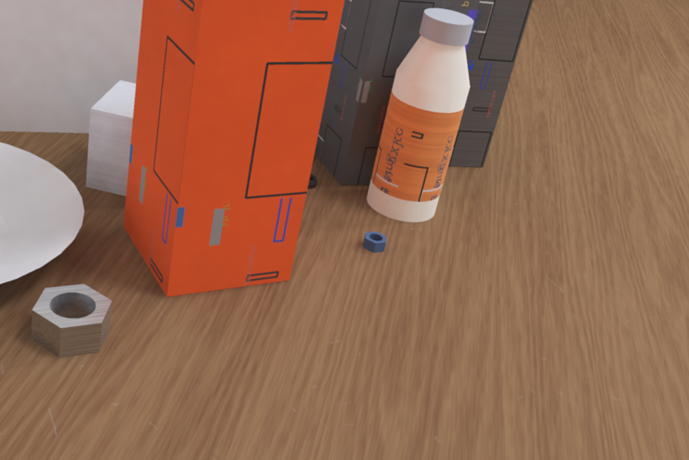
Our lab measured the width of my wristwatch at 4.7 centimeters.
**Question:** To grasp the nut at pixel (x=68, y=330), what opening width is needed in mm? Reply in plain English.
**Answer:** Probably around 35 millimetres.

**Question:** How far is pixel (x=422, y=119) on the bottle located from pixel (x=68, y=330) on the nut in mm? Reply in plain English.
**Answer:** Around 256 millimetres.

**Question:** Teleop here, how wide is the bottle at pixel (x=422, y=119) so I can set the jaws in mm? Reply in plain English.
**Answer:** Something like 45 millimetres.

